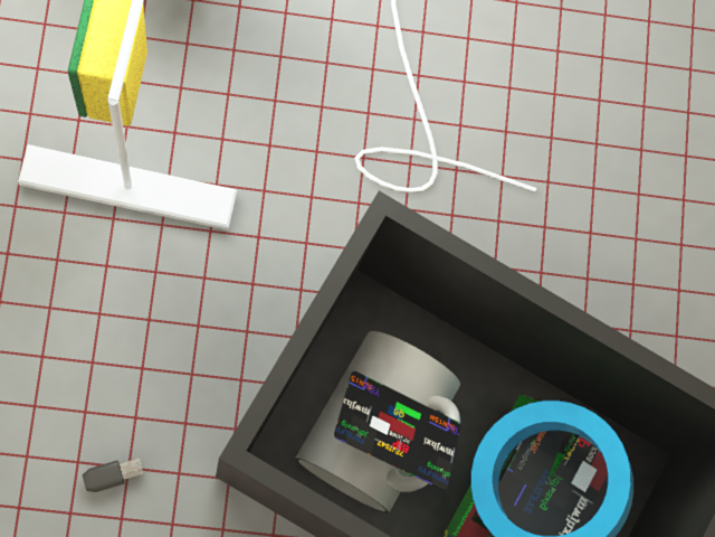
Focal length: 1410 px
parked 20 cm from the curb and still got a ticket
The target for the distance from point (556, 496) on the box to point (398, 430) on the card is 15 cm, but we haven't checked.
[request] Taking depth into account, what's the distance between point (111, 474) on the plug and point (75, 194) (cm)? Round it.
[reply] 21
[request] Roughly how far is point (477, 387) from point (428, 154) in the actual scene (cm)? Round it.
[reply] 18
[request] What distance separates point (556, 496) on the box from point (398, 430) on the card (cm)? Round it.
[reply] 12
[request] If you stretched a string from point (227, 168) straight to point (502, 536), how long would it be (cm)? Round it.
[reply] 36
